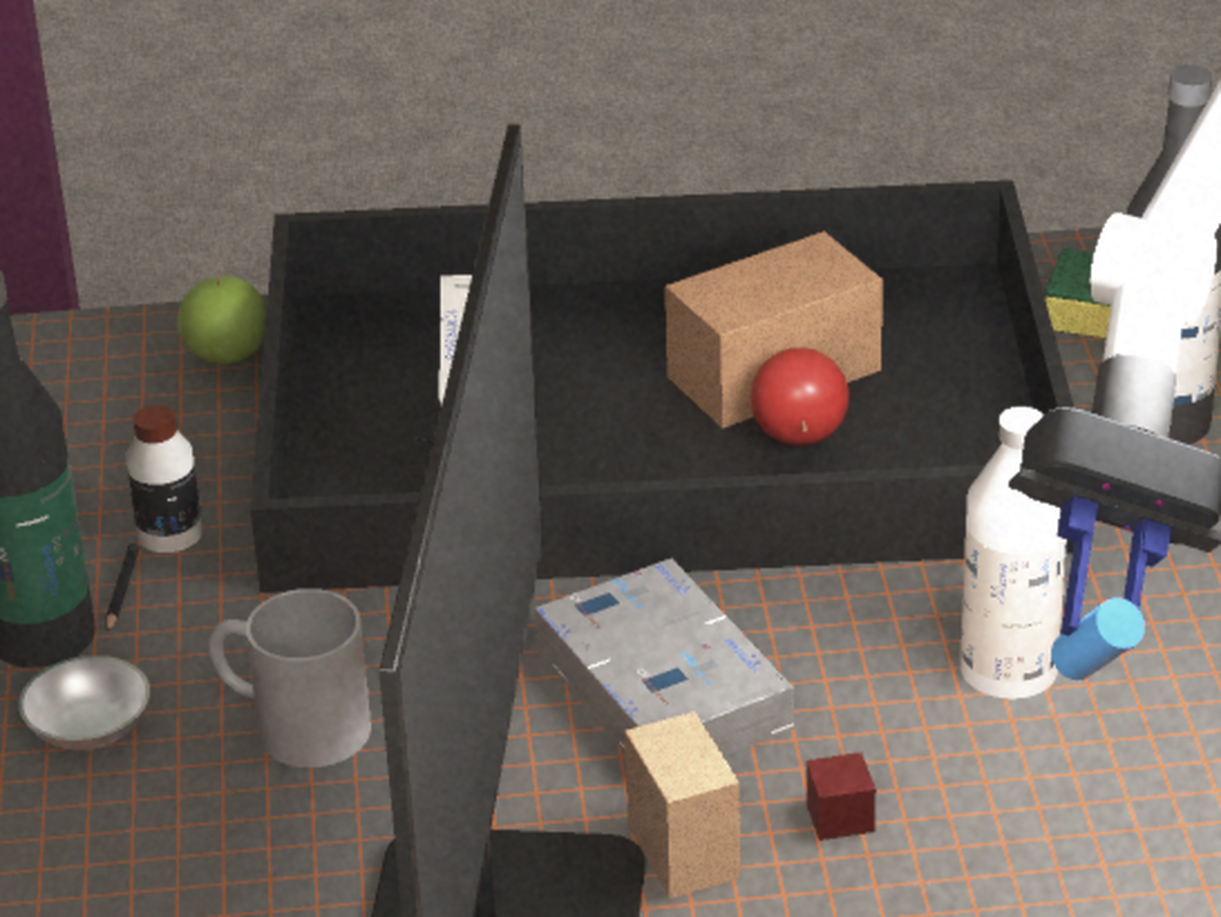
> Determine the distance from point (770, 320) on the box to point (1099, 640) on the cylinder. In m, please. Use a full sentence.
The segment joining point (770, 320) on the box and point (1099, 640) on the cylinder has a length of 0.67 m.
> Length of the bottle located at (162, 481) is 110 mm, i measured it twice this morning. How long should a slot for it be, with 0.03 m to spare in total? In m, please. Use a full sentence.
That comes to 0.14 m.
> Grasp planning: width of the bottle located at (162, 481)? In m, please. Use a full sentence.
The bottle located at (162, 481) has a width of 0.05 m.
